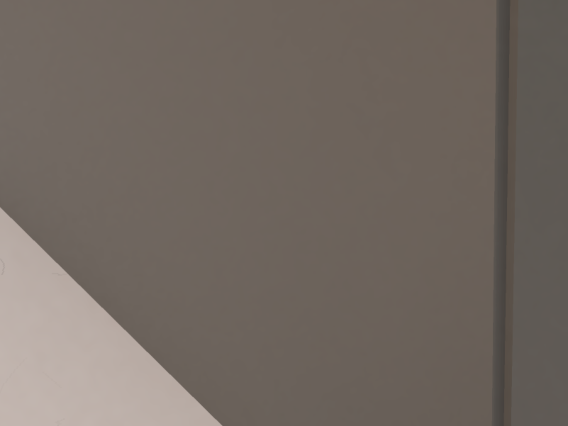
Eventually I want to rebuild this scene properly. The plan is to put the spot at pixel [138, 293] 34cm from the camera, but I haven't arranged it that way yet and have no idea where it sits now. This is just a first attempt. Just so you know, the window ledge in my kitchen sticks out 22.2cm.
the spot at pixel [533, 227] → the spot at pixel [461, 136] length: 2.6cm
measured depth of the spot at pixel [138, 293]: 50cm
